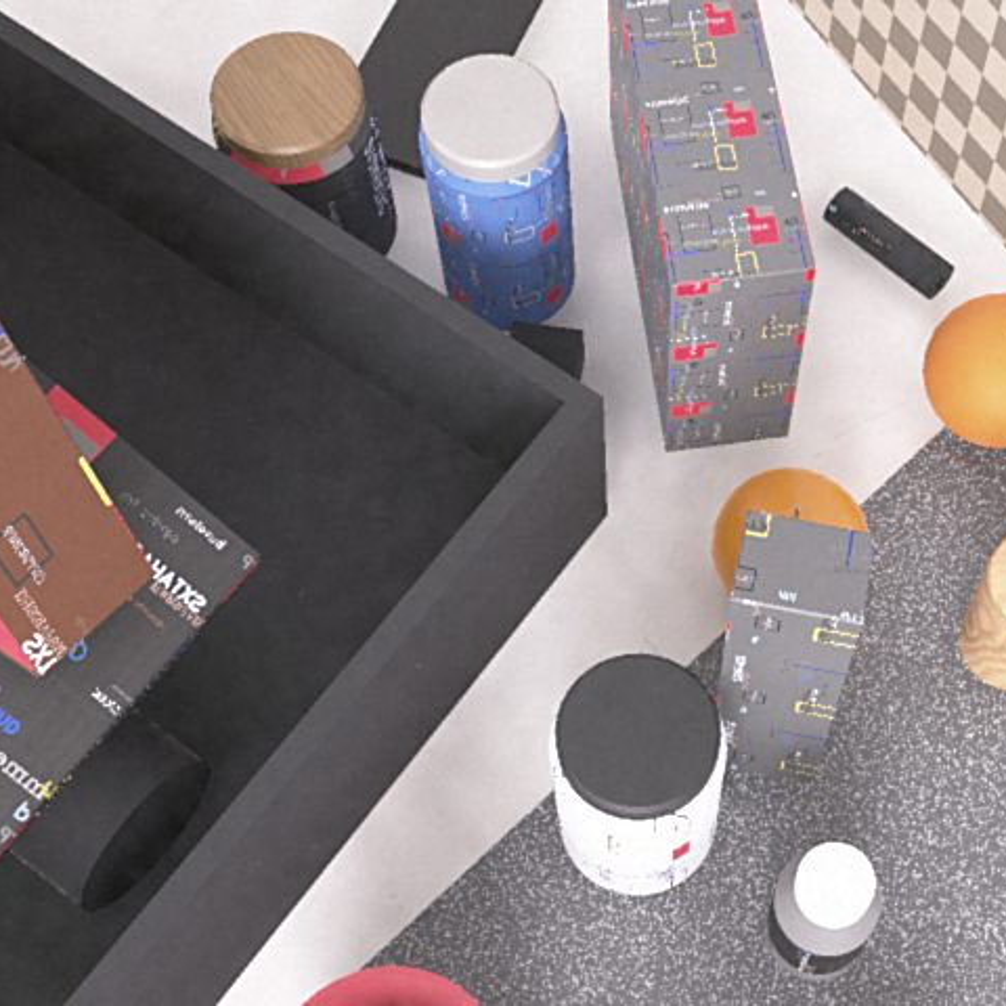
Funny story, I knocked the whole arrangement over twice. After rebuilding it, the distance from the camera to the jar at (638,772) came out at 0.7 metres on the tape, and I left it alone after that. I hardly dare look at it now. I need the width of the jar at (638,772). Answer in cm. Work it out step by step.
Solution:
Distance from the camera = 70.0 cm (as stated)
Edge pixels: (554, 774), (722, 774)
Size in pixels = 722 − 554 = 168 px
Focal length ≈ 1820 px
Real size = distance from the camera × size in pixels ÷ focal length = 70.0 × 168 ÷ 1820 = 6.5 cm
